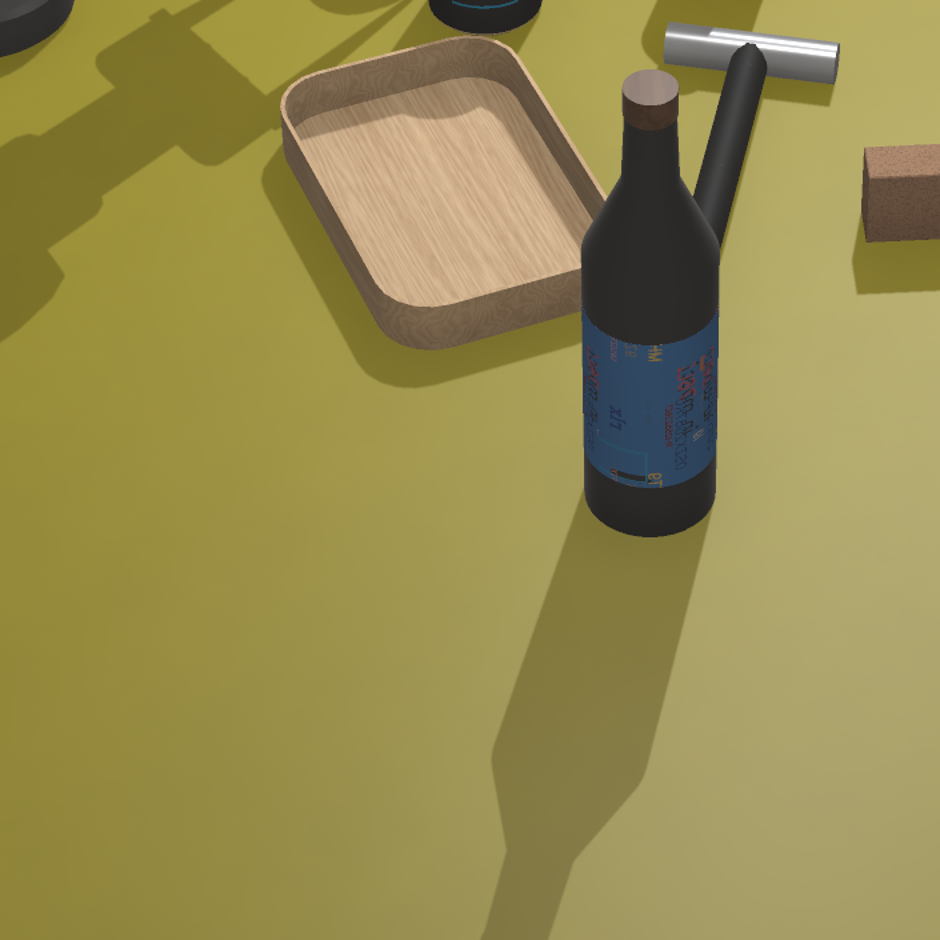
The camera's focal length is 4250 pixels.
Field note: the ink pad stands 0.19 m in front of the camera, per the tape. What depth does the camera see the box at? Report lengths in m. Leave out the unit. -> 2.59
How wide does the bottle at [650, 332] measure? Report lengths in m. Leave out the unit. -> 0.07
